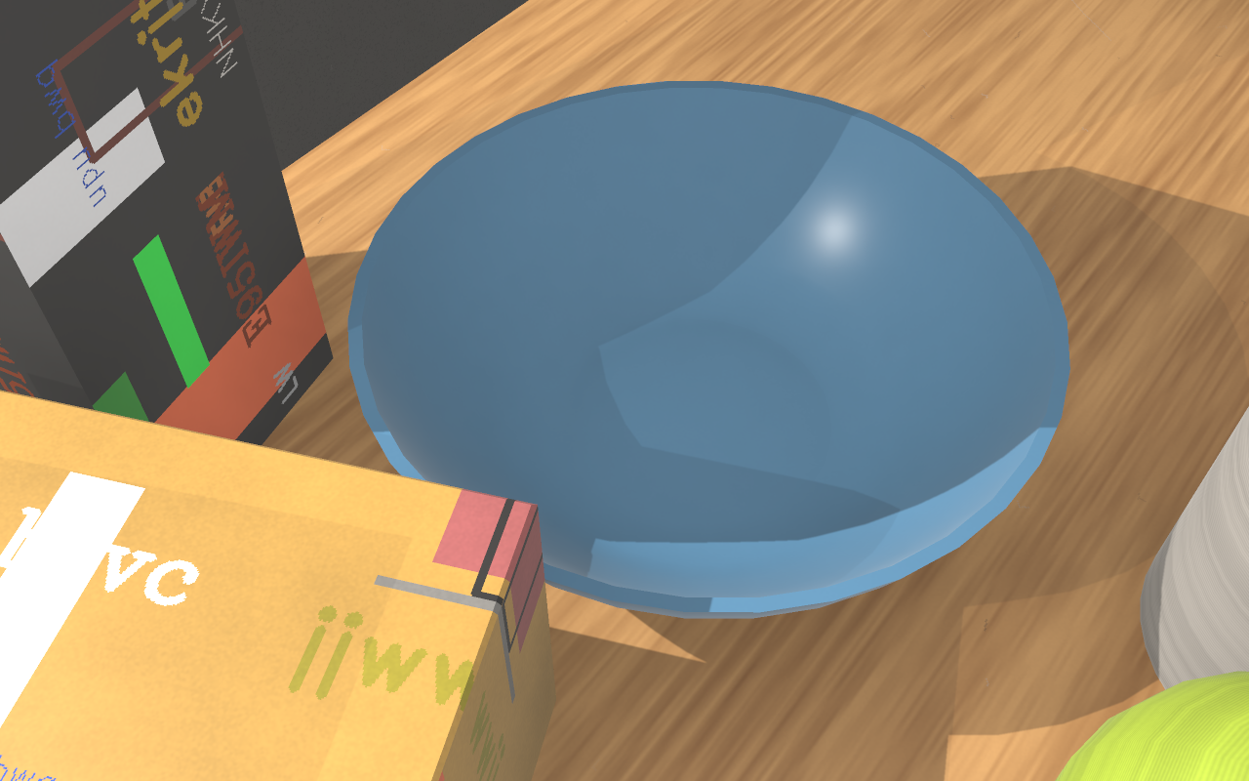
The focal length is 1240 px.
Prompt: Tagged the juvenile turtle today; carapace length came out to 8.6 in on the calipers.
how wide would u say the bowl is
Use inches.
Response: 6

